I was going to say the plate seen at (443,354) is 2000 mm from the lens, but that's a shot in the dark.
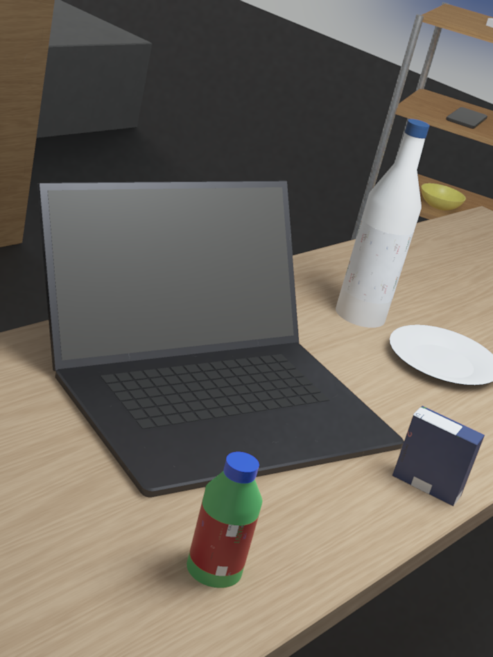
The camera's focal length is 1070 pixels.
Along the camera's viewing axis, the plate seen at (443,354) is 1534 mm out.
